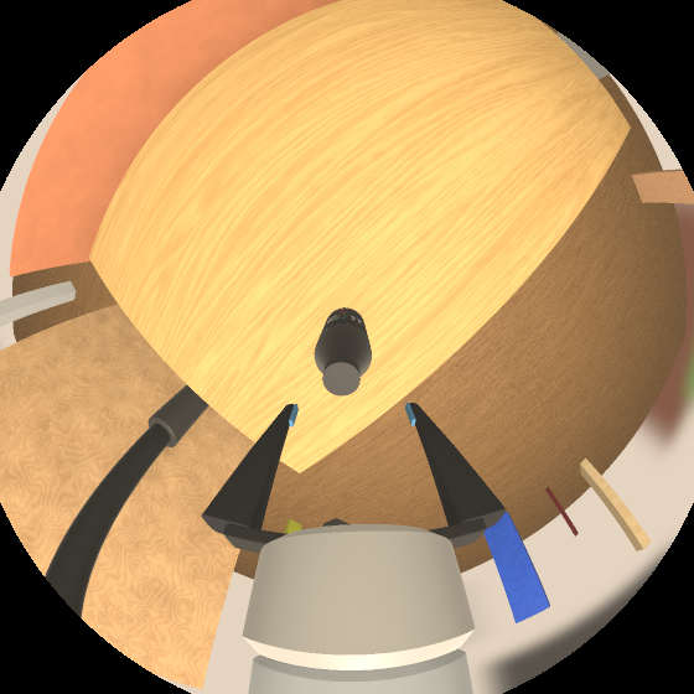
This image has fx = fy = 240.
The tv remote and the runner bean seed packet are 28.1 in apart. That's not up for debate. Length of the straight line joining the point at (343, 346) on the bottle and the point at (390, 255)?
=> It comes to 6.8 in.
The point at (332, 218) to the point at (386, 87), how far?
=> 10.4 in or so.
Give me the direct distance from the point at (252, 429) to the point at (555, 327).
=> 60.6 in or so.
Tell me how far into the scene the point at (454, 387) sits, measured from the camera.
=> Roughly 43.9 in from the viewpoint.
